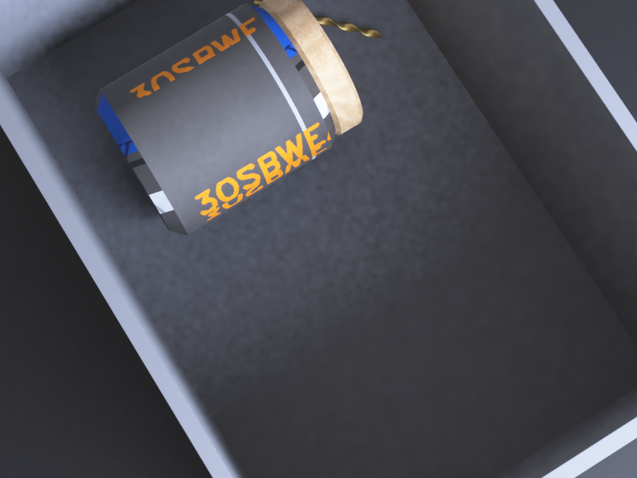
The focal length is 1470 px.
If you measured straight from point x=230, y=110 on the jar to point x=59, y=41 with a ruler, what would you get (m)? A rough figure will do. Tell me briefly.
Roughly 0.12 metres in a straight line.
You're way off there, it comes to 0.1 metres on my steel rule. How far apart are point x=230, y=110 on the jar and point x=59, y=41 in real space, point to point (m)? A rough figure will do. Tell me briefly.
0.1 metres
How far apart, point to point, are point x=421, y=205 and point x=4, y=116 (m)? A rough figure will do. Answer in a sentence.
It comes to 0.19 metres.
